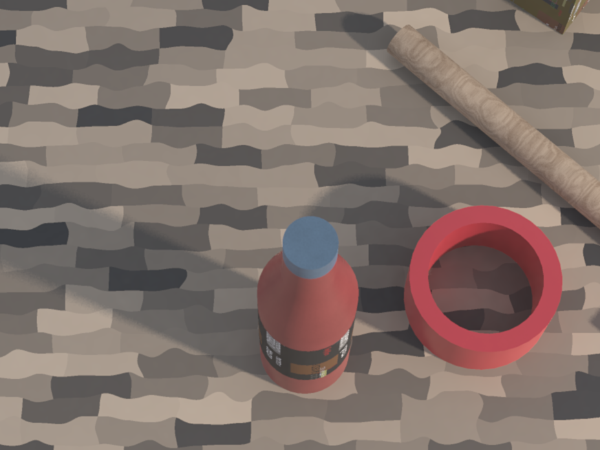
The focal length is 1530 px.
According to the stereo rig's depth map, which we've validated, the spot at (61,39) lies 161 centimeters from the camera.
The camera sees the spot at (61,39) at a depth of 161 centimeters.
